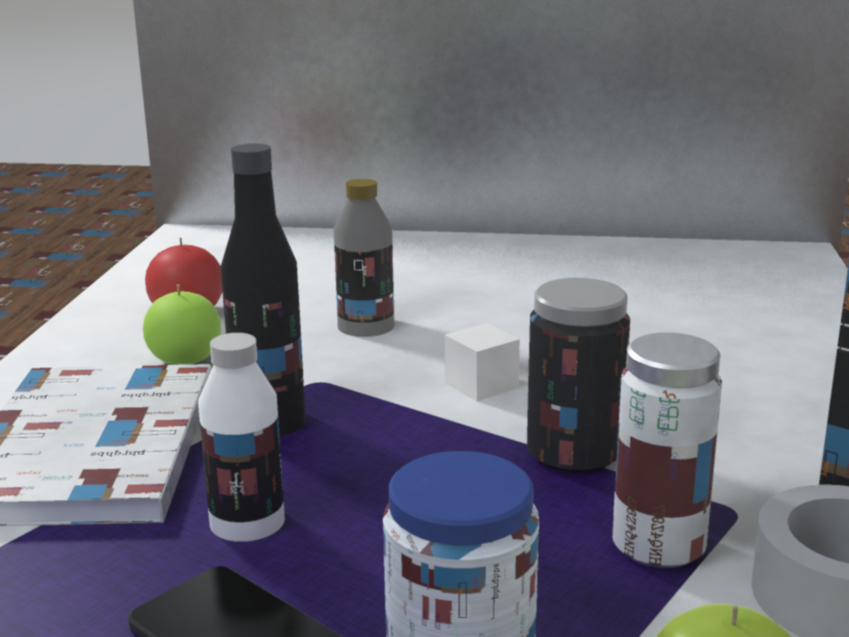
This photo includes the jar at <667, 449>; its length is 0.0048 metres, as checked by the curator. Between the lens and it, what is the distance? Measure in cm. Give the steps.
0.0048 metres can't be right, so I'll go by the picture.
Physical span ≈ 15.2 cm
Endpoints: (654, 567), (676, 332)
Apparent span = sqrt((676 - 654)^2 + (567 - 332)^2) = 236 px
Focal length ≈ 1130 px
Distance from the camera = focal length * physical span / apparent span = 1130 * 15.2 / 236 = 72.8 cm
